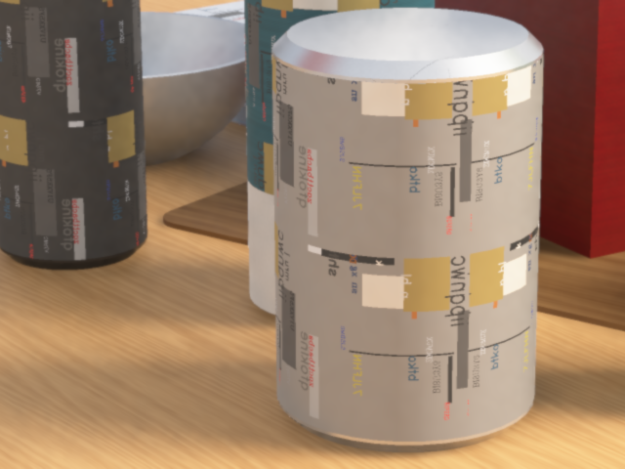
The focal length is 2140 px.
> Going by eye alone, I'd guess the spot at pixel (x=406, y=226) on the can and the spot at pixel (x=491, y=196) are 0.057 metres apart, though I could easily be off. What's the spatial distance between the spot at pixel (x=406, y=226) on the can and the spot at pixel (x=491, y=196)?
Approximately 0.024 metres.
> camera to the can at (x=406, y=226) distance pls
Estimated at 0.562 metres.
